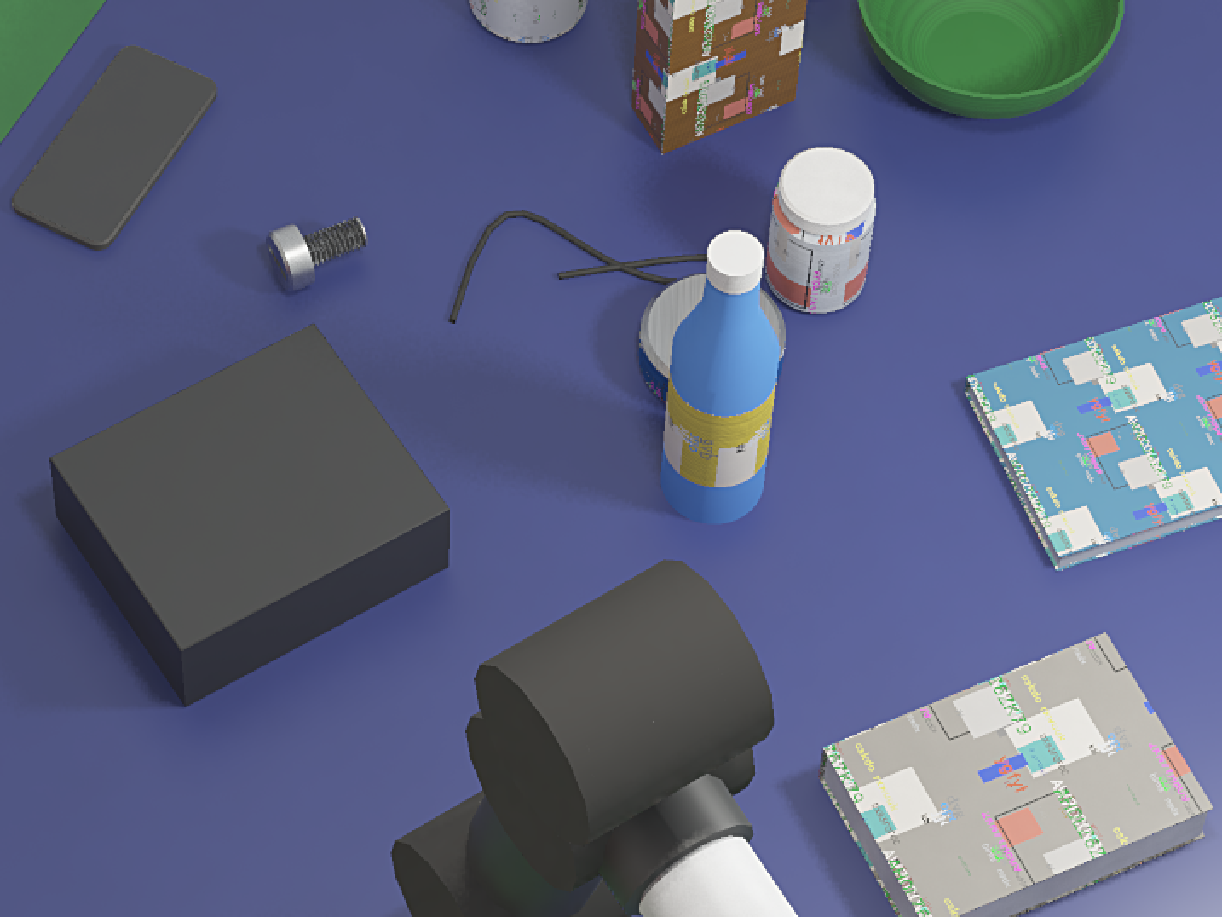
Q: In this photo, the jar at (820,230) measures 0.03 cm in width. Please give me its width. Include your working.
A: 0.03 cm can't be right, so I'll go by the picture.
Depth ≈ 273.2 cm
Endpoints: (771, 222), (869, 236)
Apparent size = √((869 - 771)² + (236 - 222)²) = 99 px
Focal length ≈ 4700 px
True size = depth · apparent size / focal length = 273.2 · 99 / 4700 = 5.8 cm
